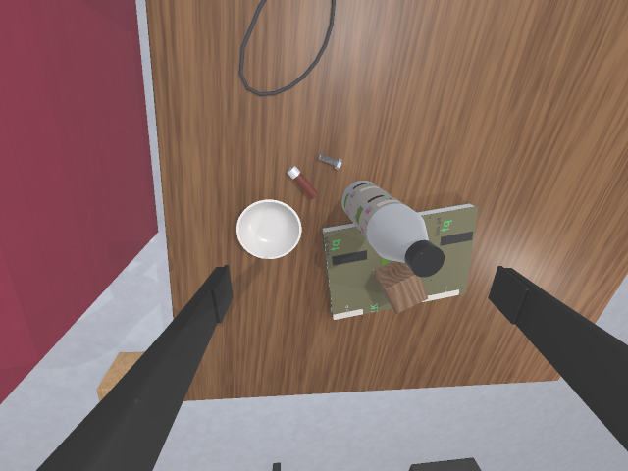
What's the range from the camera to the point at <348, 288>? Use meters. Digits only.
0.443
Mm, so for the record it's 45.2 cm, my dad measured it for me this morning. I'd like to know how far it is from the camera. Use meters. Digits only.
0.452
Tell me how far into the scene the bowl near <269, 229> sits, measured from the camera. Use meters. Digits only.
0.406
